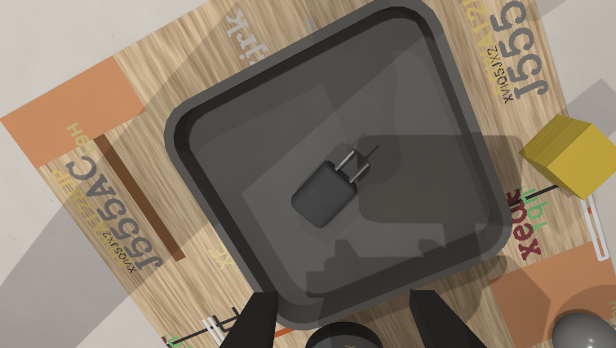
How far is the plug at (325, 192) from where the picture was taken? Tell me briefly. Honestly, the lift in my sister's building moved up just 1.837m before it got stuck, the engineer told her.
Close to 0.237m.

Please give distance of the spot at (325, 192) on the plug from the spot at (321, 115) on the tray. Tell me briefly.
About 0.051m, straight-line.

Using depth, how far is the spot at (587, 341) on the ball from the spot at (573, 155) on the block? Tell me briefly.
Straight line: 0.137m.

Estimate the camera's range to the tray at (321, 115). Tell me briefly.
It's 0.243m away.

